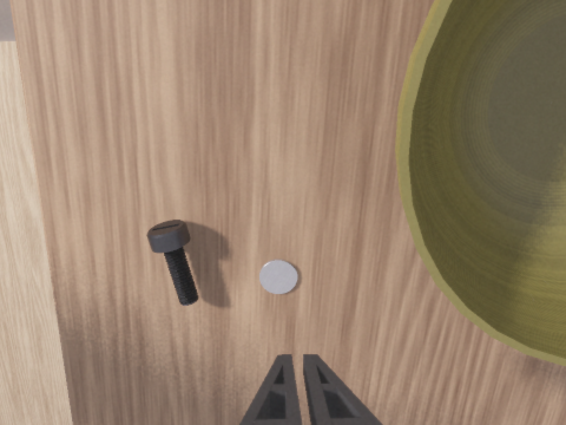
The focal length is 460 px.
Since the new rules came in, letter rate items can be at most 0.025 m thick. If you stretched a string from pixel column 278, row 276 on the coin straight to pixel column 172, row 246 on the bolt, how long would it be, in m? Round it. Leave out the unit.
0.06
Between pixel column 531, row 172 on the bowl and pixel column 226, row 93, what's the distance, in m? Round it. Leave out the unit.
0.14
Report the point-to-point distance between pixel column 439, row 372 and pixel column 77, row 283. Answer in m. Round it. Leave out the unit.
0.2
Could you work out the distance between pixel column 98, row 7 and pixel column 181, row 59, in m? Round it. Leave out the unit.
0.04
